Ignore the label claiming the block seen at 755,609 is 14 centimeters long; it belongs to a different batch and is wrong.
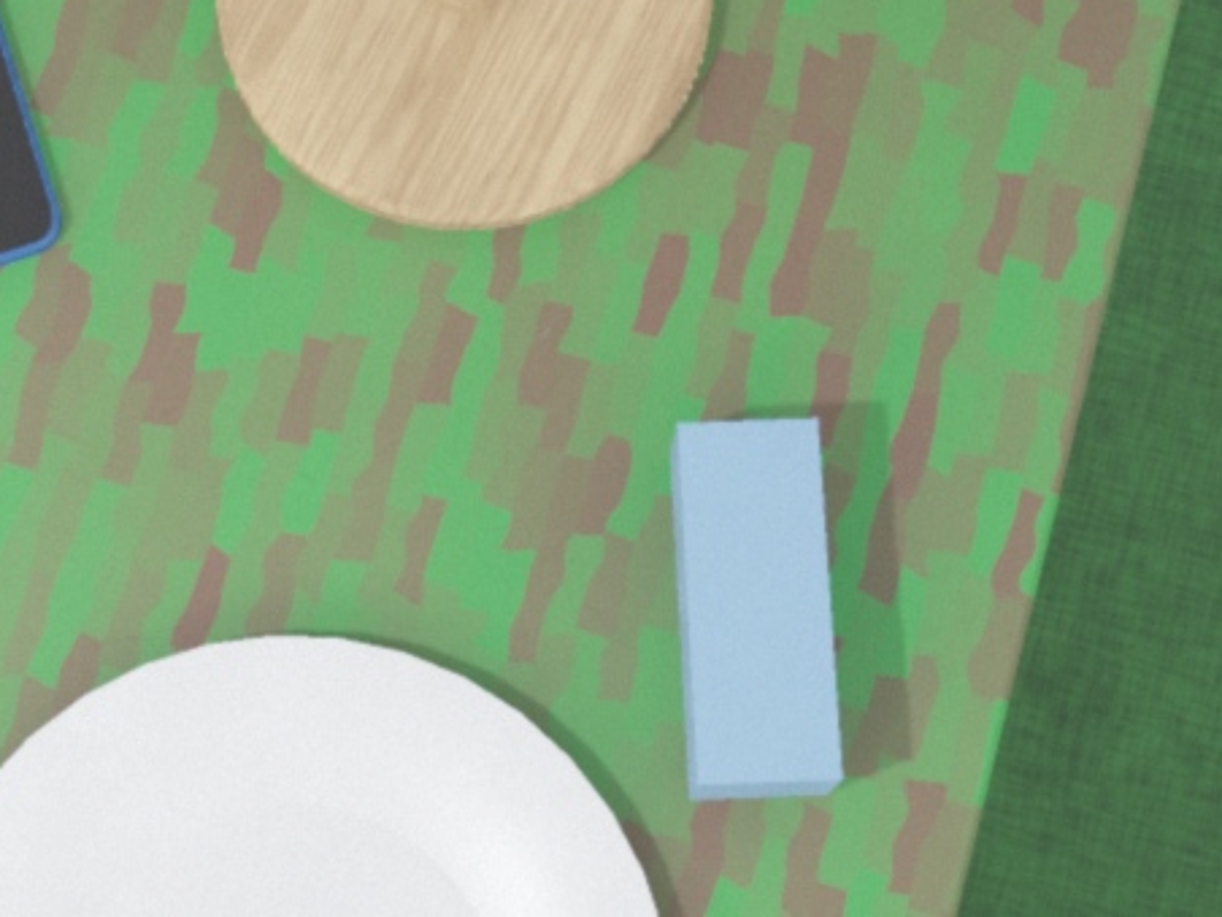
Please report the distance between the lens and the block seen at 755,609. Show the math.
True span ≈ 10.8 cm
Opposite edges: (745, 423), (765, 795)
Span in pixels = √((765 − 745)² + (795 − 423)²) = 373 px
Focal length ≈ 3380 px
Distance = focal length × true span / span in pixels = 3380 × 10.8 / 373 = 97.9 cm
